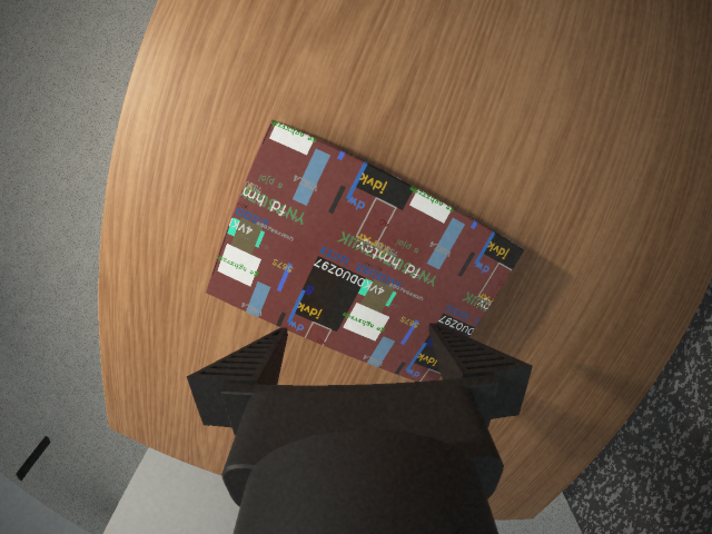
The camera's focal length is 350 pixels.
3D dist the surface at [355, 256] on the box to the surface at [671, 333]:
37.1 cm
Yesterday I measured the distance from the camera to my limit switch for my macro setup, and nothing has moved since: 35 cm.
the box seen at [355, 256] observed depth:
20.7 cm
